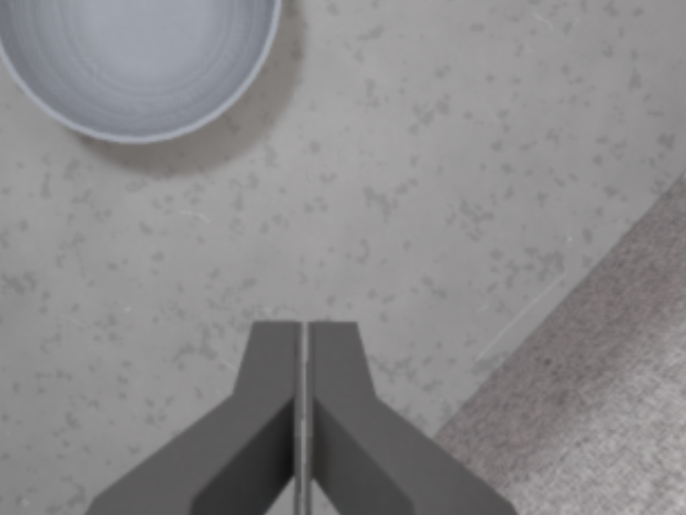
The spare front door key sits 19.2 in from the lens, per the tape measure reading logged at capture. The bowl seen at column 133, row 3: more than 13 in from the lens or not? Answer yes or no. Yes
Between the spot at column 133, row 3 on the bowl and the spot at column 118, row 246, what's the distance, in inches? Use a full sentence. Measured point to point, the spot at column 133, row 3 on the bowl and the spot at column 118, row 246 are 5.2 in apart.
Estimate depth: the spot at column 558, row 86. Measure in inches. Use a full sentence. The camera is separated from the spot at column 558, row 86 by 16 in.
